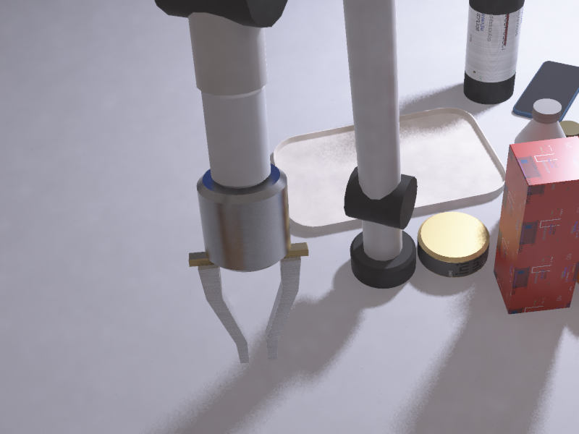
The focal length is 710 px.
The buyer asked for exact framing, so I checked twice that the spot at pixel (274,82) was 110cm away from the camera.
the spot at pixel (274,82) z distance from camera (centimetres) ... 110
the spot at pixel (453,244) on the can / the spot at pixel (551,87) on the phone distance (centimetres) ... 36.3
